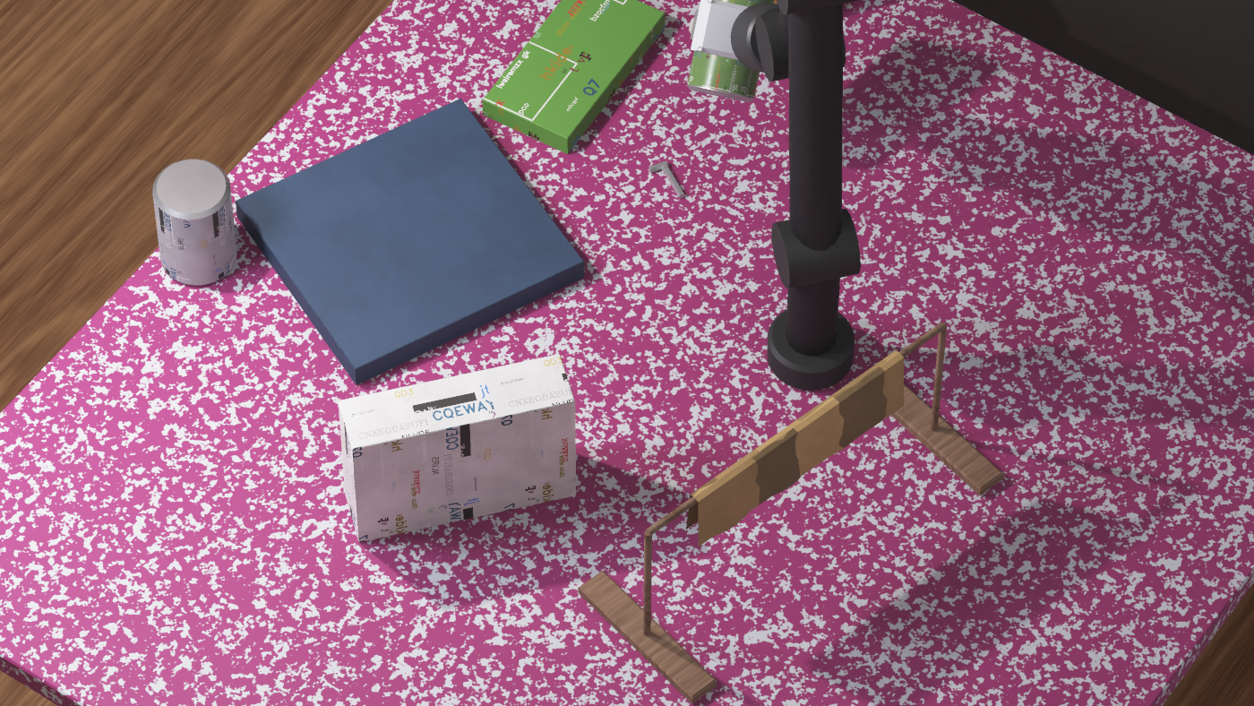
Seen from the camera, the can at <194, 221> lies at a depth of 474 cm.
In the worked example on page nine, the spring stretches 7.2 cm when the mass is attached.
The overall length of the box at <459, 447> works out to 22 cm.
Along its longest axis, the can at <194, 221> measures 12 cm.
